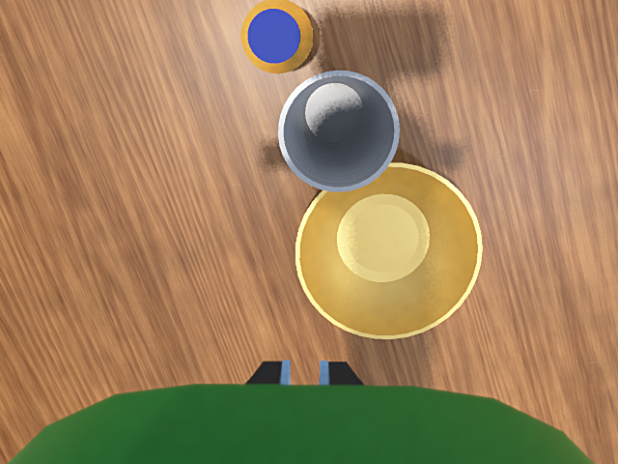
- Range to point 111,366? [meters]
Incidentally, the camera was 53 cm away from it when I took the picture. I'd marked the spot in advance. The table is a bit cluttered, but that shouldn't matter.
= 0.53
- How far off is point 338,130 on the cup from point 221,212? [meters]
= 0.11
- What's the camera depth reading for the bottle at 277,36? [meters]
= 0.36
